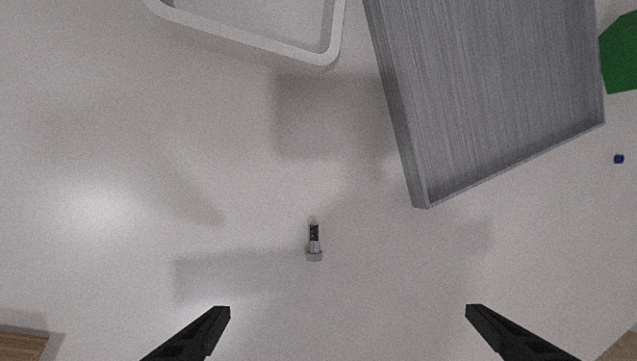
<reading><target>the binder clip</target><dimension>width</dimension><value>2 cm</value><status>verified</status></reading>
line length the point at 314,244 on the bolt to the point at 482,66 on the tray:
18.5 cm
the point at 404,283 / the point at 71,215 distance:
19.5 cm
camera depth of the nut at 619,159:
29.1 cm
